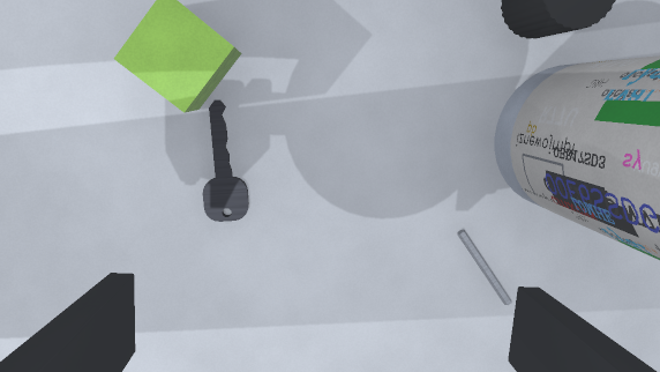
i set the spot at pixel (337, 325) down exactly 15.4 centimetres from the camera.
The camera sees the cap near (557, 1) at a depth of 11.7 centimetres.
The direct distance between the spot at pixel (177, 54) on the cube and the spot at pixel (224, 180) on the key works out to 4.1 centimetres.
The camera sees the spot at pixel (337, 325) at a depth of 15.4 centimetres.
